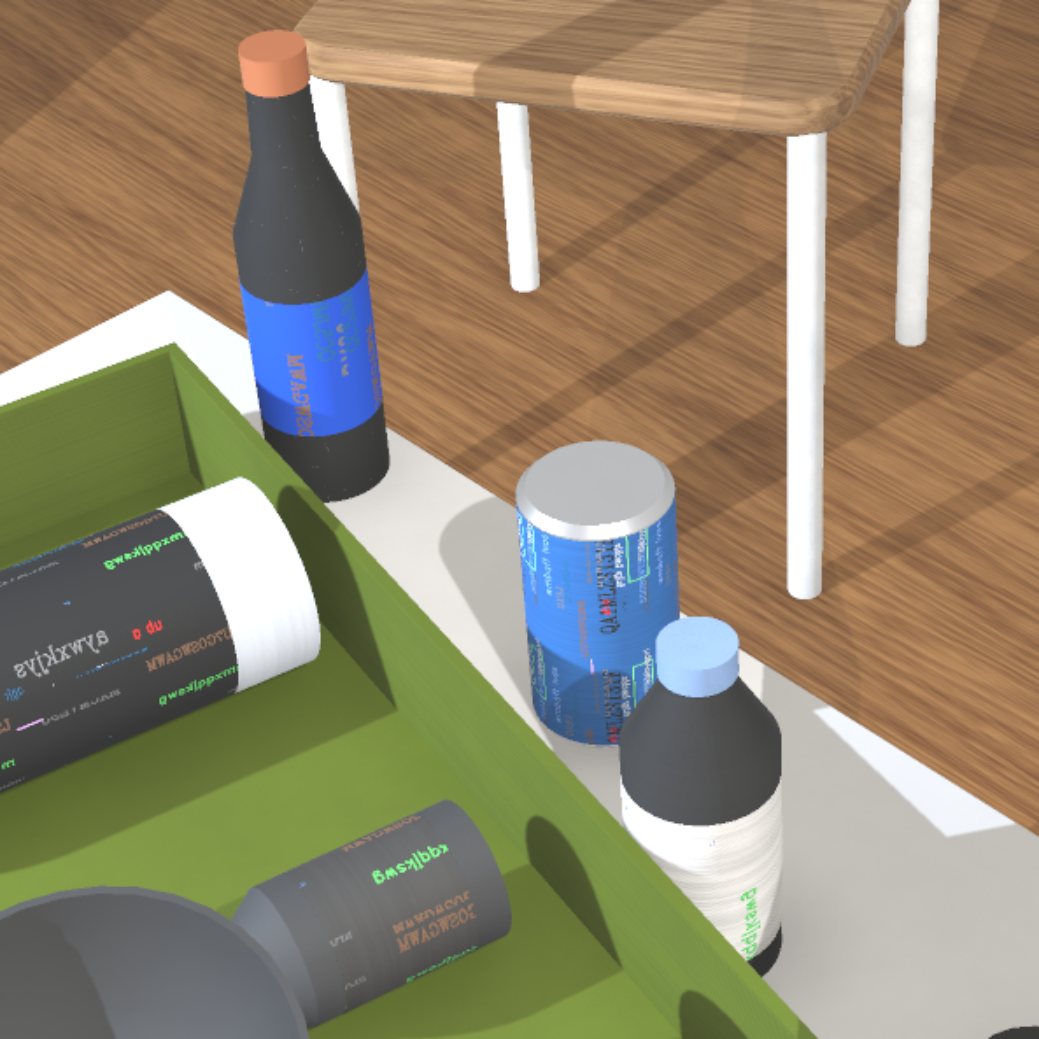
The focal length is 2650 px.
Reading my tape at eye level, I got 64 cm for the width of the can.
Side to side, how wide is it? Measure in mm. I think there's been a mix-up: it looks like 64 millimetres, not 64 cm.
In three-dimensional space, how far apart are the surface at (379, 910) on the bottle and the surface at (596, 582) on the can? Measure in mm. Around 170 millimetres.
